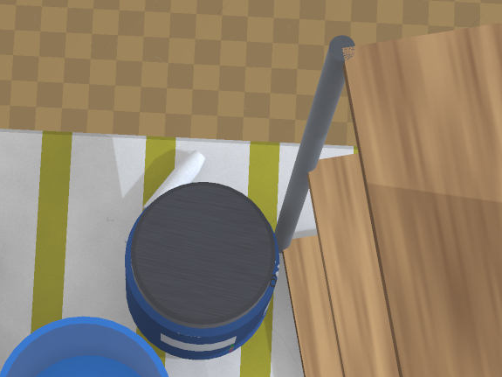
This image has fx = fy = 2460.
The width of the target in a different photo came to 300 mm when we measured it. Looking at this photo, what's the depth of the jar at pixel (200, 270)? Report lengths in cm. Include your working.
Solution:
Physical size ≈ 6.6 cm
Edge pixels: (125, 271), (278, 271)
Size in the image = 278 - 125 = 153 px
Distance = focal length · physical size / size in the image = 2460 · 6.6 / 153 = 106.1 cm
